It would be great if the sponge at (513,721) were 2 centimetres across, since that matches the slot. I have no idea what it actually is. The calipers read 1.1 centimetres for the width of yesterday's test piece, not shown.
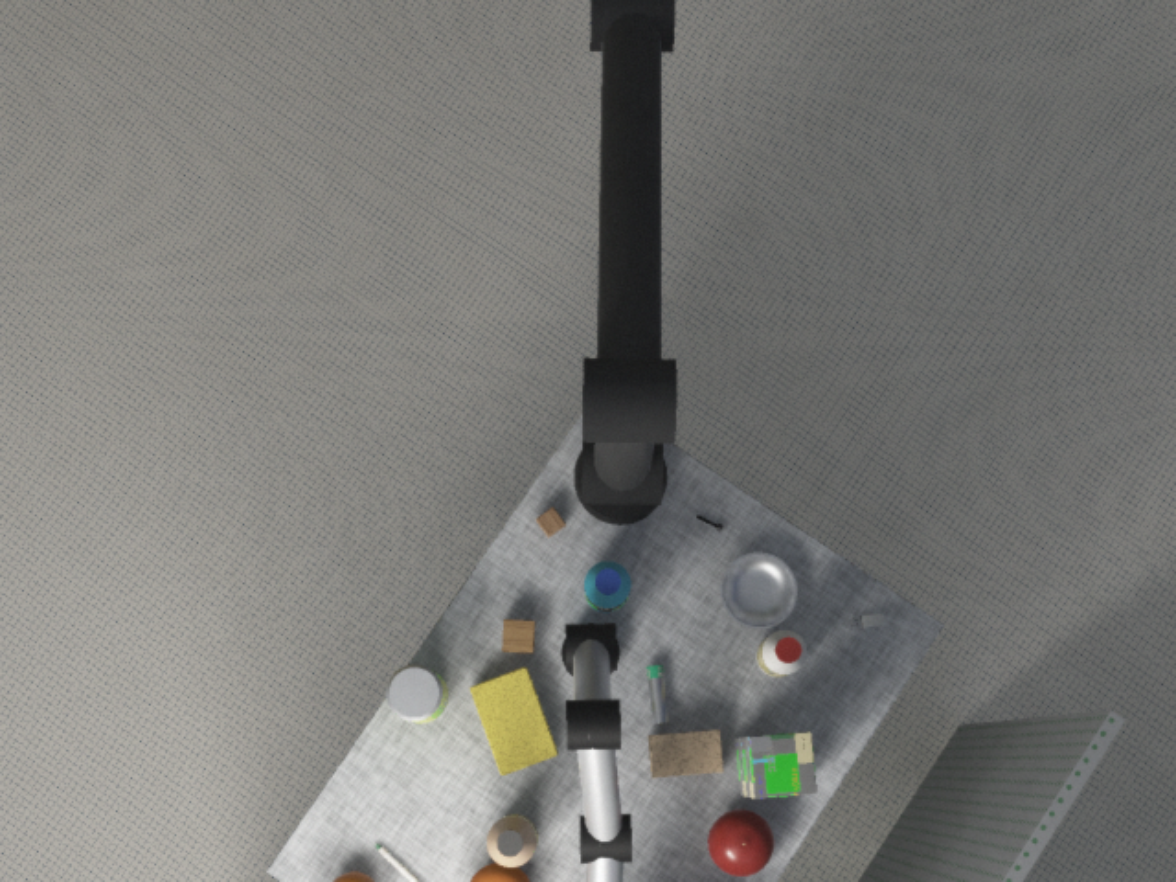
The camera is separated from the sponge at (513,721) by 257 centimetres.
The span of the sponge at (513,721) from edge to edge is 7 centimetres.
